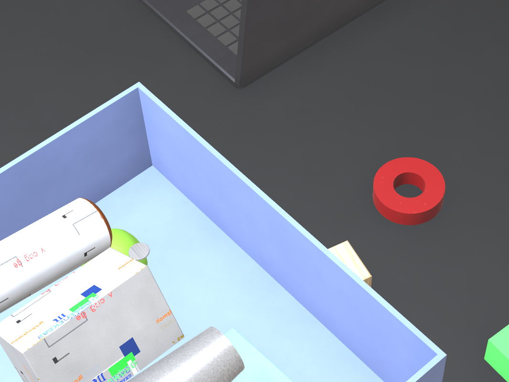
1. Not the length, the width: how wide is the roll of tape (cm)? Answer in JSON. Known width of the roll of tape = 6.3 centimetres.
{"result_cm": 6.3}
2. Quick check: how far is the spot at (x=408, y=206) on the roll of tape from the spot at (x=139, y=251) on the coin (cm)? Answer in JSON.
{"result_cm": 23.8}
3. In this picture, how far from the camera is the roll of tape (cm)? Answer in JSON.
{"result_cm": 99.8}
